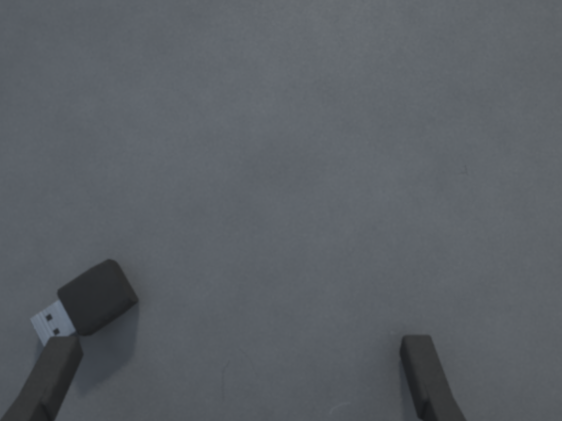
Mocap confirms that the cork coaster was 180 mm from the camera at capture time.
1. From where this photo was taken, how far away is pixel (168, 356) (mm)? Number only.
149
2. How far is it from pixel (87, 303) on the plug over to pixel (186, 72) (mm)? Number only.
89
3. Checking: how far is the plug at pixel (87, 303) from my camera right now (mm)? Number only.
146
